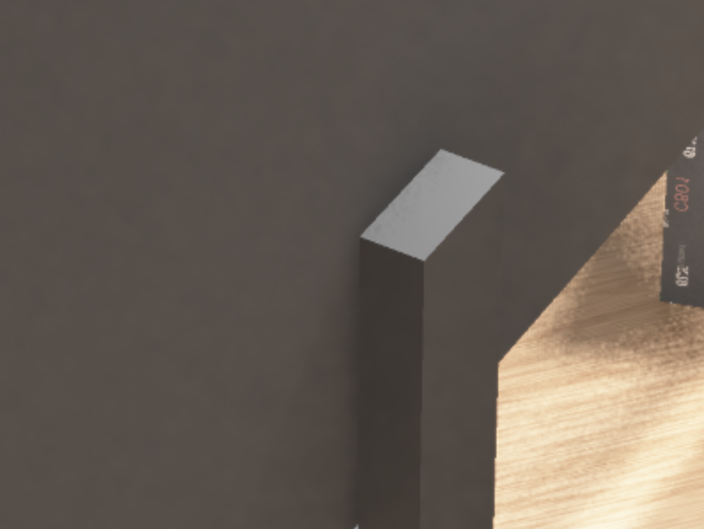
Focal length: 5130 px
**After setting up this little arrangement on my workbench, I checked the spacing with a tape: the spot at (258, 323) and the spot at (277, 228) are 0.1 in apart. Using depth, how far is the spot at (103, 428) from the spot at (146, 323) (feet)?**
around 0.1 feet

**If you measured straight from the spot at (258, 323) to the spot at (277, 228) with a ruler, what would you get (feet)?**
Roughly 0.1 feet. The 0.1 in figure must have the wrong number or unit.

